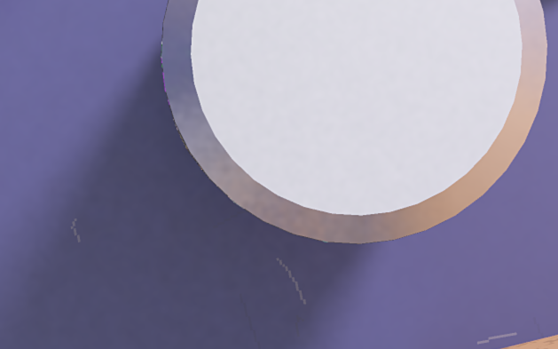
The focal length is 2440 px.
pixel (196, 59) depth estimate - 33 cm.
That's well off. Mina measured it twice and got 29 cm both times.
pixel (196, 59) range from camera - 29 cm.
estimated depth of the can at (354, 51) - 29.1 cm.
